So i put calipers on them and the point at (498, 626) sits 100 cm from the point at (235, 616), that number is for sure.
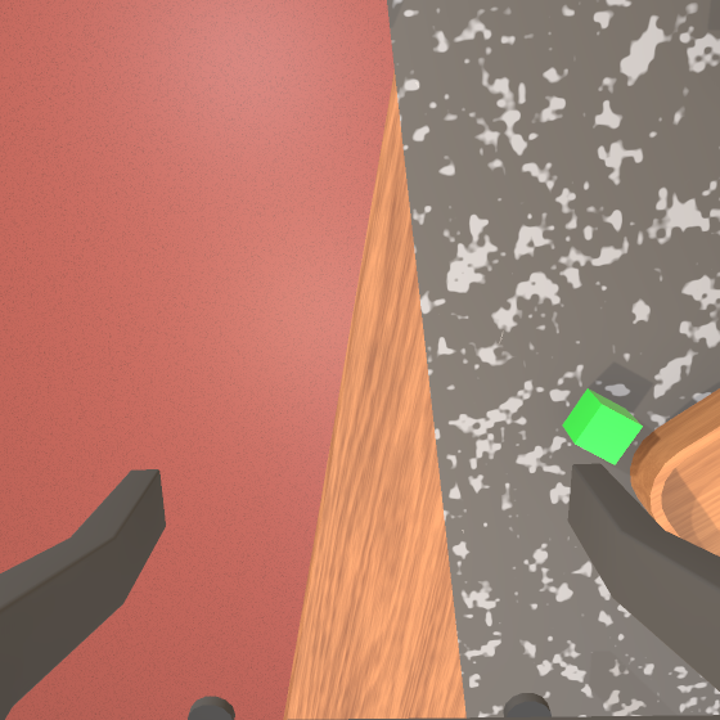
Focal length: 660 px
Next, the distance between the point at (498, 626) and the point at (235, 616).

100 cm.

